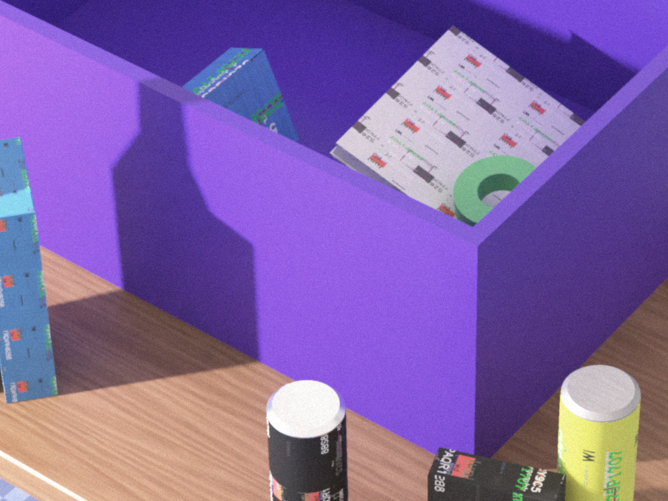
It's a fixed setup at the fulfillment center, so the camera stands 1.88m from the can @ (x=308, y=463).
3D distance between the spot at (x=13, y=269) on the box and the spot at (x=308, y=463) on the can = 0.27m.
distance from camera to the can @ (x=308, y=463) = 1.88m.
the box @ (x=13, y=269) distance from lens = 1.99m.
